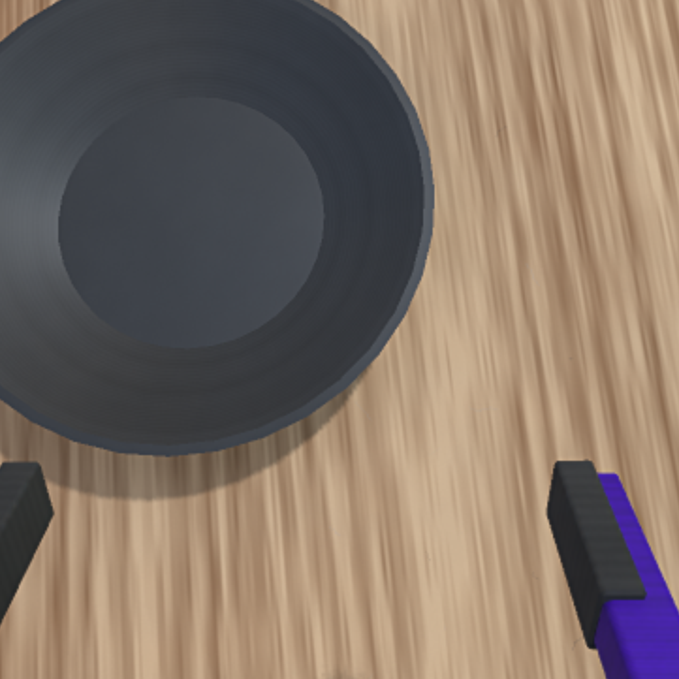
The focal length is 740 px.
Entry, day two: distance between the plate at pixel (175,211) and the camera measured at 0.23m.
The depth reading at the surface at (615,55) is 0.242m.
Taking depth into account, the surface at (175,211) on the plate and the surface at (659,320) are 0.153m apart.
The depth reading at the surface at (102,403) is 0.206m.
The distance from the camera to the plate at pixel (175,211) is 0.23m.
